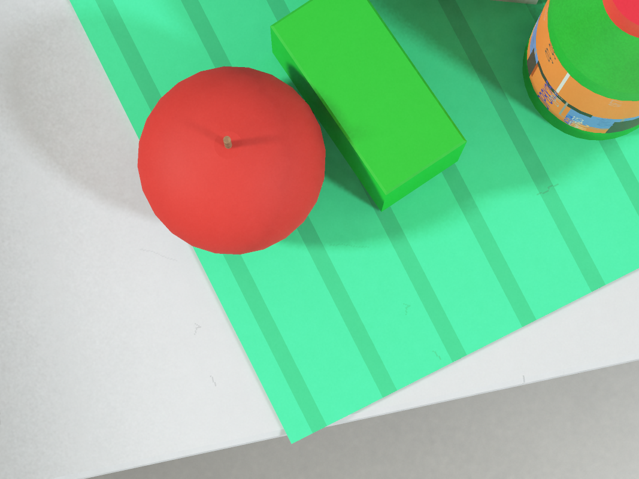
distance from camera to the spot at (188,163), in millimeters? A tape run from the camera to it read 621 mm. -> 621 mm
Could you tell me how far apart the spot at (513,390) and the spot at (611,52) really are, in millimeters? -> around 772 mm
